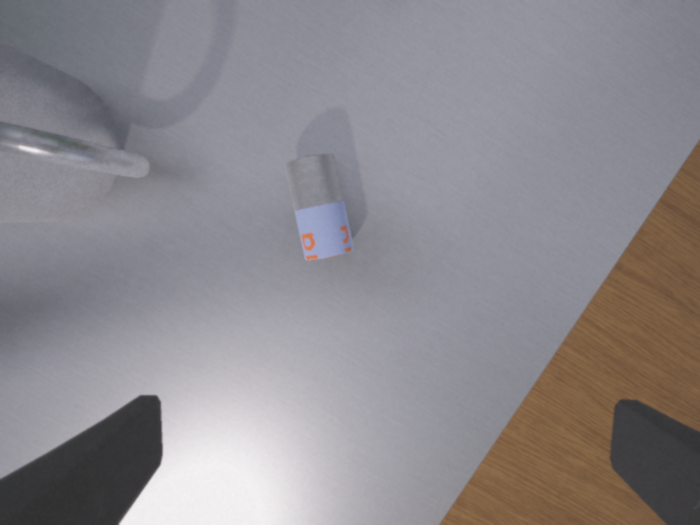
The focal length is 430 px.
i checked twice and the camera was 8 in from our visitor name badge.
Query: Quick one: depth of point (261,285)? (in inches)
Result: 9.4
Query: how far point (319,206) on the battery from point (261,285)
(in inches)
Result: 2.4
